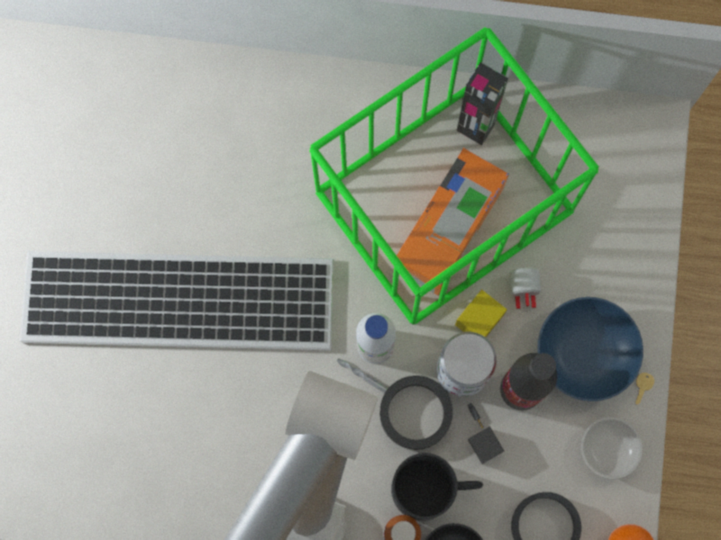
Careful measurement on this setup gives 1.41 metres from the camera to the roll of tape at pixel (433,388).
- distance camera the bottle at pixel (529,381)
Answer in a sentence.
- The distance between the lens and the bottle at pixel (529,381) is 1.29 metres.
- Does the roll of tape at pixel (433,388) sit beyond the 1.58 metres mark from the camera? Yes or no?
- No
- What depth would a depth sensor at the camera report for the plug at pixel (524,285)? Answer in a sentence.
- Relative to the camera, the plug at pixel (524,285) sits at a depth of 1.42 metres.
